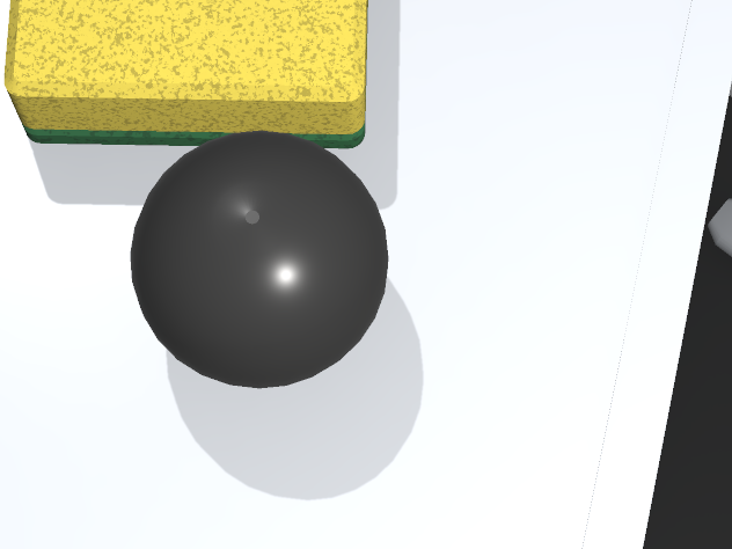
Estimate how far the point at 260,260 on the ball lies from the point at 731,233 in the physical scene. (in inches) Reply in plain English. Between the point at 260,260 on the ball and the point at 731,233, the distance is 15.1 in.
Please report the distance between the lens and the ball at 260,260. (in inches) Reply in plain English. The depth at the ball at 260,260 is 12.5 in.
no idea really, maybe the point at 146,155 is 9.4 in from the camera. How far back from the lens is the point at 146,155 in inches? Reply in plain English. The point at 146,155 is at a depth of 14.5 in.
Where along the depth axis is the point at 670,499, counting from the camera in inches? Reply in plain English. The camera is separated from the point at 670,499 by 25.9 in.
